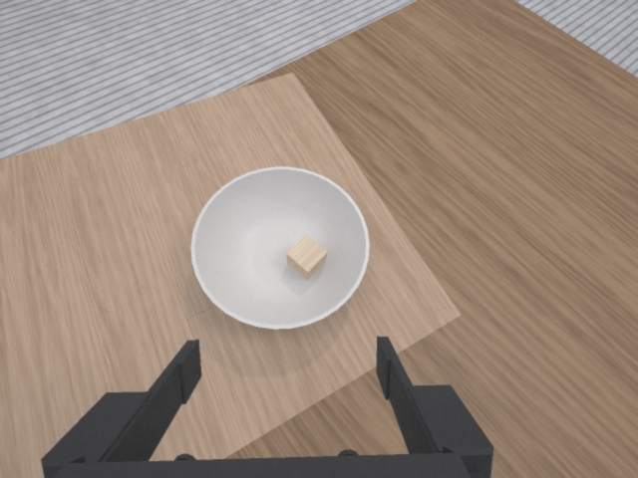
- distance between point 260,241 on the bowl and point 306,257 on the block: 6 centimeters.
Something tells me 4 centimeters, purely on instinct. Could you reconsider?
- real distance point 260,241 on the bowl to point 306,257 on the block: 6 centimeters.
